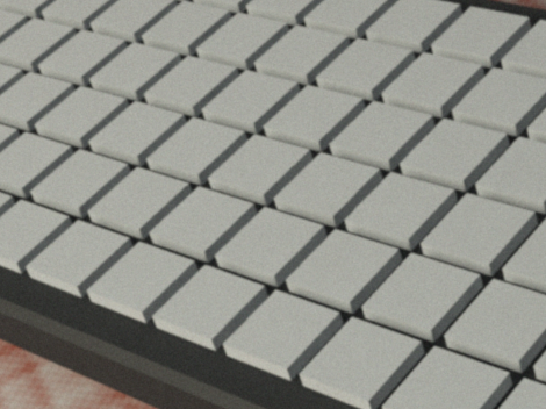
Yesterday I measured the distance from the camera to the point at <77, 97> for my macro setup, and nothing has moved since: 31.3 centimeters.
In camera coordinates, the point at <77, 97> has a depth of 31.3 centimeters.
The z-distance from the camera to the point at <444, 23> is 29.9 centimeters.
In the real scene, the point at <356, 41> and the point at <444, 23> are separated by 1.7 centimeters, point to point.
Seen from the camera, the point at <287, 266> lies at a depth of 25.7 centimeters.
